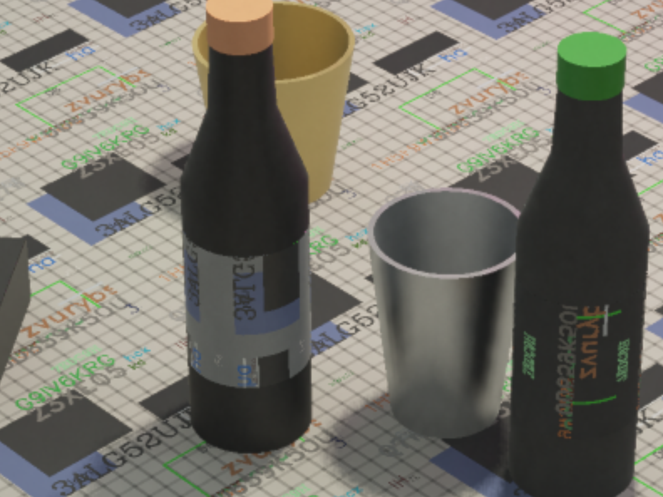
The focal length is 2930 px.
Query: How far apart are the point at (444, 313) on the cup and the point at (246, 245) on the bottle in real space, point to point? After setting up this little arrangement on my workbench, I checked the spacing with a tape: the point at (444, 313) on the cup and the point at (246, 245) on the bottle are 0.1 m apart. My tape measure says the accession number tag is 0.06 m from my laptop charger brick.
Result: The answer is 0.1 m.
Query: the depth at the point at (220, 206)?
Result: The depth is 1.34 m.
